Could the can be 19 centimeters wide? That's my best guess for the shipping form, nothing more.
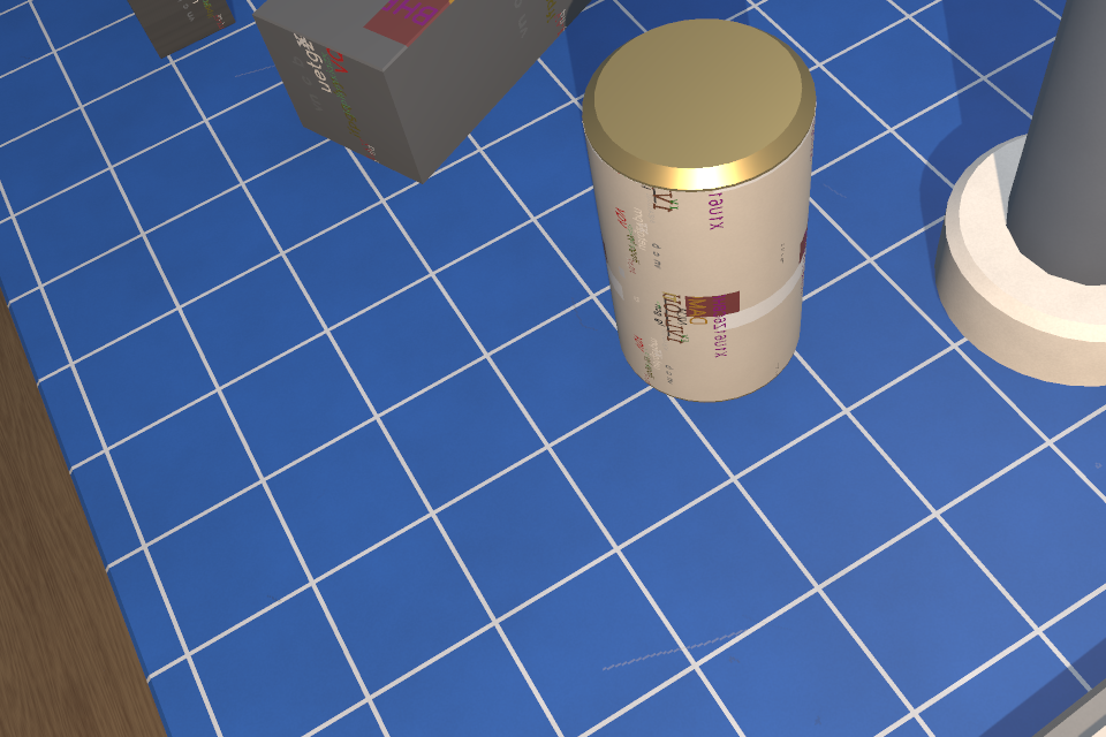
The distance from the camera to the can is 31.5 centimeters.
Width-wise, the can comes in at 6.3 centimeters.
